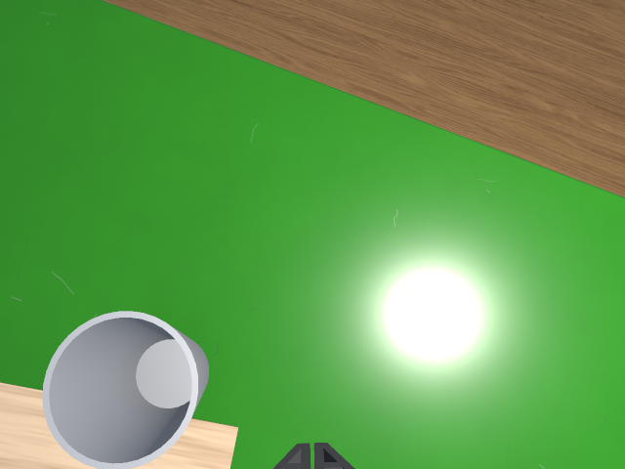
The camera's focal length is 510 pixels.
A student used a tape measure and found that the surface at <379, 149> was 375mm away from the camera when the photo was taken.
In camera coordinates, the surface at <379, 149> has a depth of 375mm.
